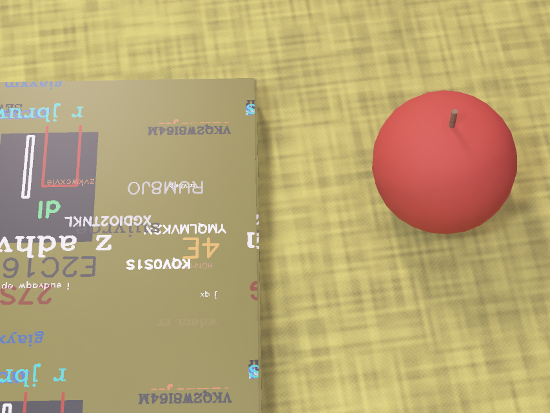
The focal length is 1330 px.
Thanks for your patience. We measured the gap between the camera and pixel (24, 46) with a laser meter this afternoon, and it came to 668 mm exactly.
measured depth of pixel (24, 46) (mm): 668
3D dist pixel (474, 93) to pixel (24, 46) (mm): 226
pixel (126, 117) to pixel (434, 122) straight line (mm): 147
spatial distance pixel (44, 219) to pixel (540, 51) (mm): 261
